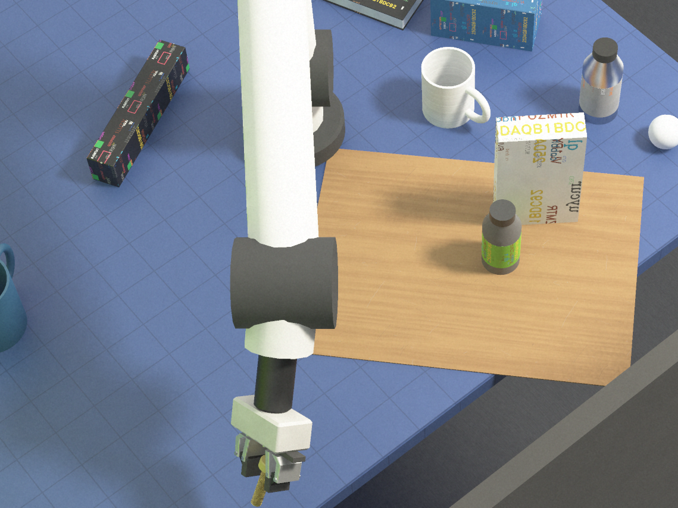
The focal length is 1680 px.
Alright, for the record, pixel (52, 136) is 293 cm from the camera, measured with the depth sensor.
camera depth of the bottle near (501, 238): 263 cm.
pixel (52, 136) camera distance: 293 cm.
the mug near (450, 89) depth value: 280 cm.
